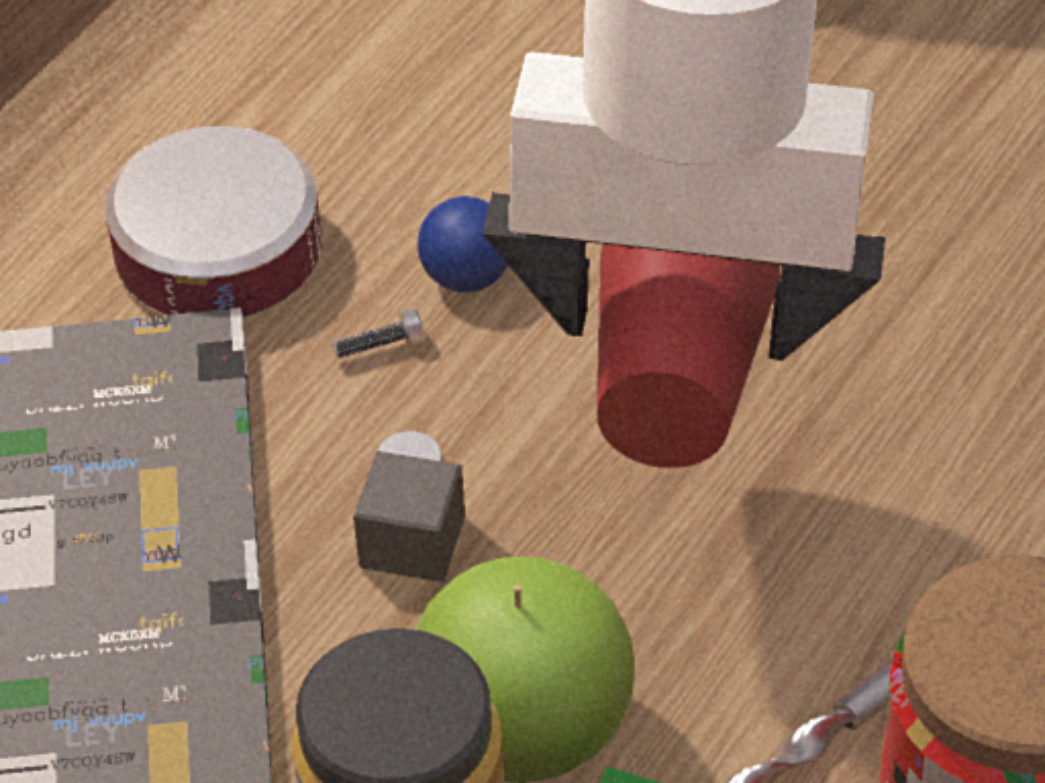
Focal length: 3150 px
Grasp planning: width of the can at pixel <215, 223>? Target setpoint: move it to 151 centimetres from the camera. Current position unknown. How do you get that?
Distance ≈ 125.4 cm
Opposite edges: (107, 222), (319, 222)
Apparent size = 319 − 107 = 212 px
Actual size = distance × apparent size ÷ focal length = 125.4 × 212 ÷ 3150 = 8.4 cm
